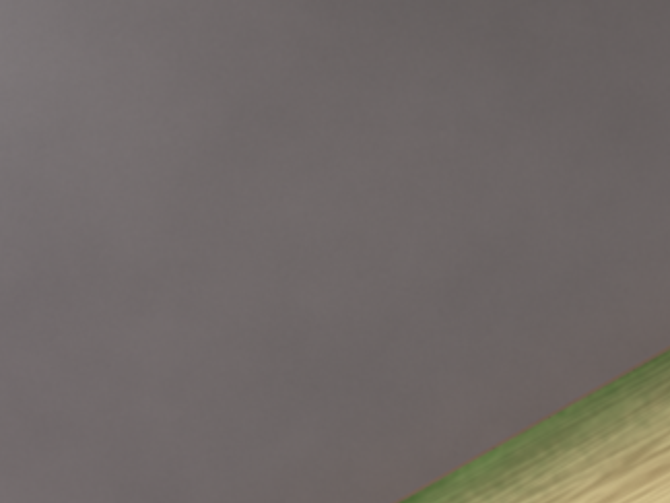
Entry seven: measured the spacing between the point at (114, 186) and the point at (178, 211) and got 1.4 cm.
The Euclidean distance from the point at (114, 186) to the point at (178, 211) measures 1.4 cm.
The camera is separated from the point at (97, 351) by 30.1 cm.
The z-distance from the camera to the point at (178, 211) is 28.7 cm.
